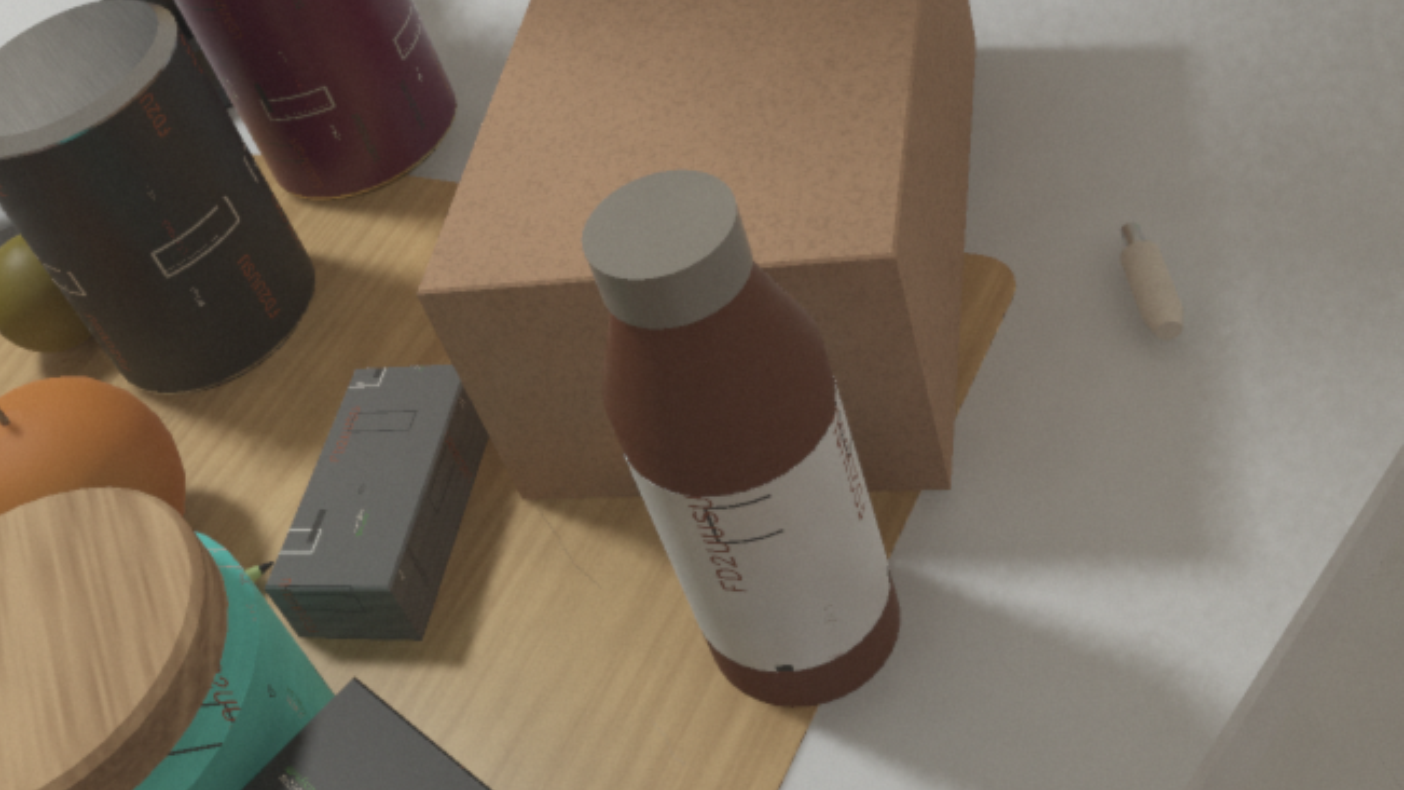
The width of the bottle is 4 cm.
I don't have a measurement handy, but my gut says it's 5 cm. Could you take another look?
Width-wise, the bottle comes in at 4 cm.
